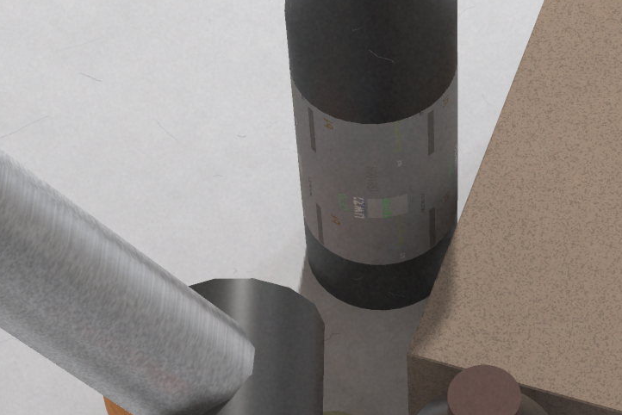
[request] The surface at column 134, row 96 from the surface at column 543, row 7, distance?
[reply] 22.9 cm
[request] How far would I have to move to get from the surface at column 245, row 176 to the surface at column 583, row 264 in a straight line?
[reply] 21.6 cm
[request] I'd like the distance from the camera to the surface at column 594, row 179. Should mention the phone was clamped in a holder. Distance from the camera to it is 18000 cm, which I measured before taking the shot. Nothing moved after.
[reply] 18000 cm can't be right. It looks like about 107.8 cm.
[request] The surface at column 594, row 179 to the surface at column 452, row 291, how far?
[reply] 9.1 cm
